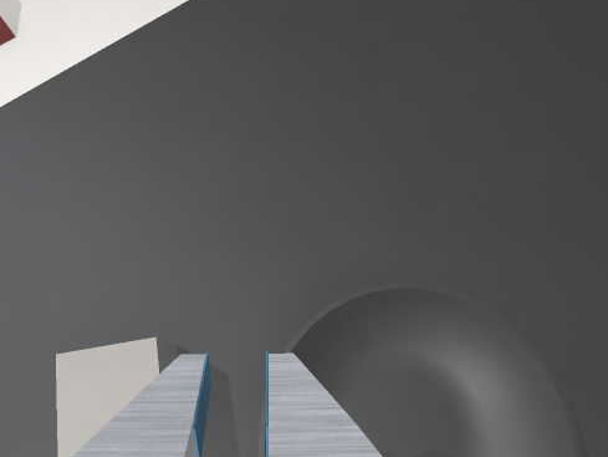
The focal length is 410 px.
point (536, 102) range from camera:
321 millimeters
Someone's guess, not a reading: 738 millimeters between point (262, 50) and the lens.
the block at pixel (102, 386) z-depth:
182 millimeters
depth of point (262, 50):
316 millimeters
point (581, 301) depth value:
270 millimeters
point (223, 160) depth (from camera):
281 millimeters
